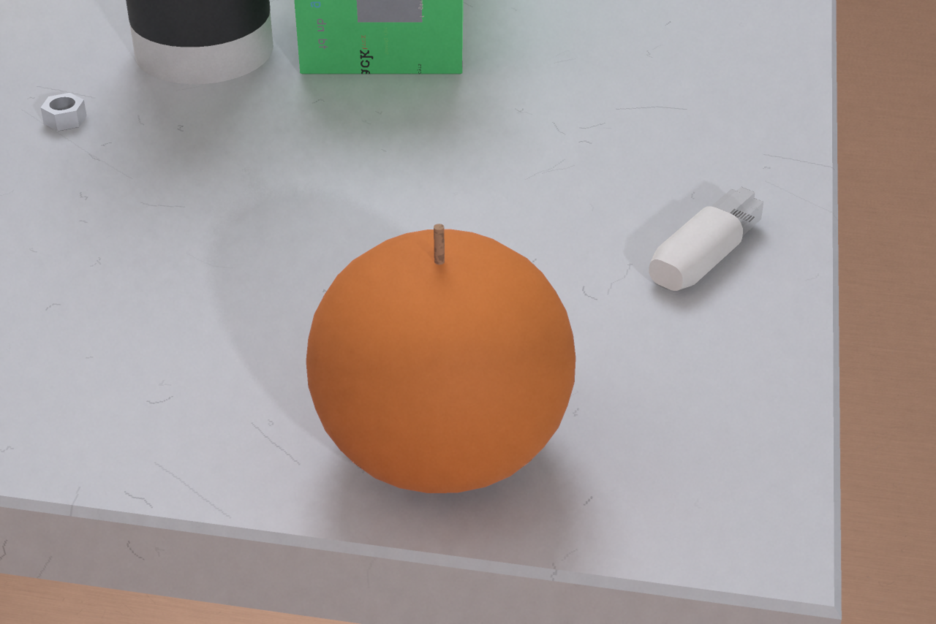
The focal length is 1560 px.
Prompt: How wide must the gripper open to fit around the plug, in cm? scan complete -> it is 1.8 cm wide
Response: 1.8 cm

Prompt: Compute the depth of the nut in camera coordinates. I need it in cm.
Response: roughly 62.8 cm

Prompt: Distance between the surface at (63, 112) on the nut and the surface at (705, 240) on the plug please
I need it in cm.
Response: roughly 26.5 cm

